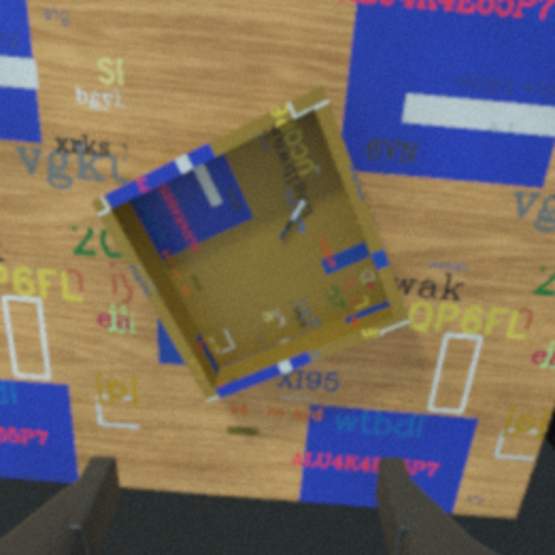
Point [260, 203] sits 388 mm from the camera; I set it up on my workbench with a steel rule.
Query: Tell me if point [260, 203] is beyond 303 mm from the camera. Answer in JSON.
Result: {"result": true}
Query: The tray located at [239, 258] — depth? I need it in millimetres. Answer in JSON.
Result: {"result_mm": 399}
